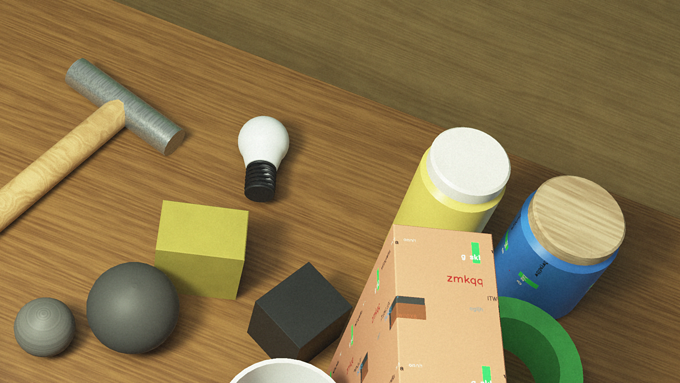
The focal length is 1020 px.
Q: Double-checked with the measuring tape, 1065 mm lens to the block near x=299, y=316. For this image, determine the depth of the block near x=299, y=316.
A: The camera is 1065 mm from the block near x=299, y=316.
